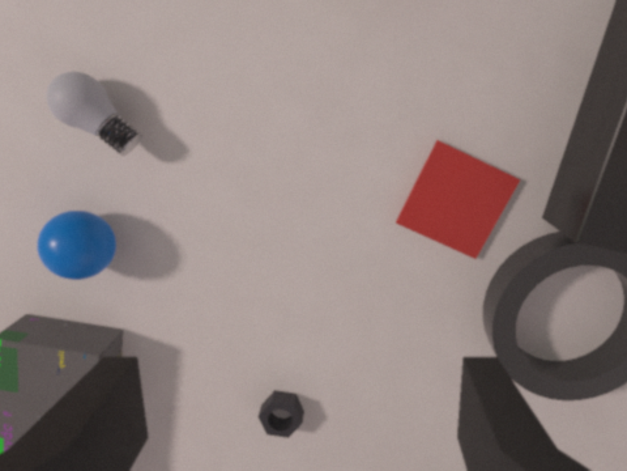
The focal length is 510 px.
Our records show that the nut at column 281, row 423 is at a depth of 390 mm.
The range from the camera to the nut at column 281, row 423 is 390 mm.
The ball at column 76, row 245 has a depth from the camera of 321 mm.
